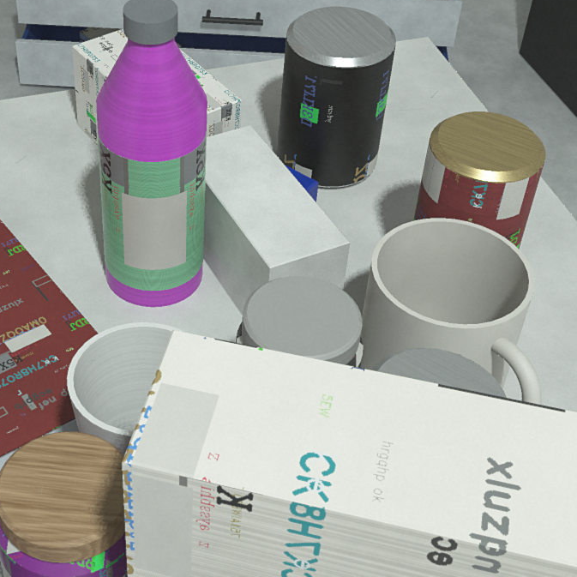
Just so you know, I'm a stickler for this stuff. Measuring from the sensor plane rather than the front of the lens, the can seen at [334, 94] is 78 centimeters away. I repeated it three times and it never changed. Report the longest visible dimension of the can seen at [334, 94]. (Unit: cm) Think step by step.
Distance from the camera ≈ 78.0 cm, as given
Edges: (322, 186), (345, 7)
Size in the image = √((345 - 322)² + (186 - 7)²) = 180 px
Focal length ≈ 1110 px
Actual size = distance from the camera × size in the image / focal length = 78.0 × 180 / 1110 = 12.6 cm
